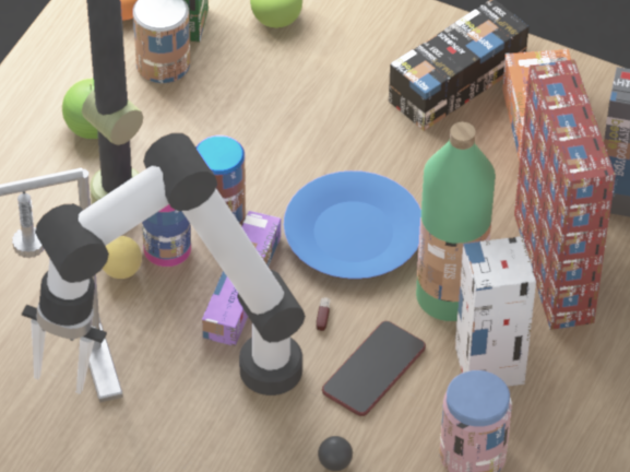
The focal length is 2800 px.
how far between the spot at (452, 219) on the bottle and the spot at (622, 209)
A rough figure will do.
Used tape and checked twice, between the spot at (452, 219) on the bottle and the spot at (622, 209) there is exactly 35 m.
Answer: It looks closer to 35 cm, so I'd double-check that 35 m.
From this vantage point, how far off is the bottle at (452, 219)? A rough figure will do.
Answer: 340 cm
